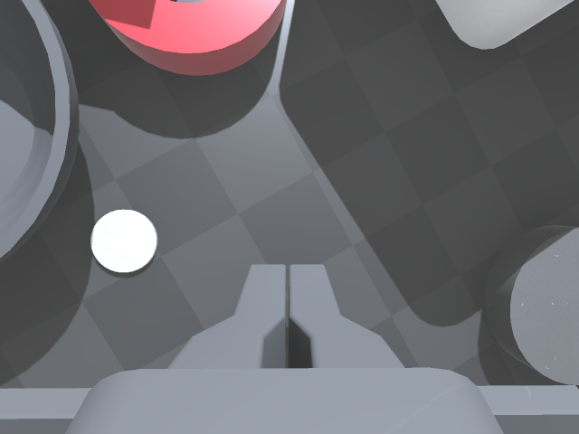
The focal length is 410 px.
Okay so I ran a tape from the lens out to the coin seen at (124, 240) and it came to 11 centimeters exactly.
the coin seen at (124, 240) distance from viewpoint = 11 centimeters
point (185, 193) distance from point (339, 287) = 5.1 centimeters
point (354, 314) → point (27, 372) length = 9 centimeters
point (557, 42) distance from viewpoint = 12.1 centimeters
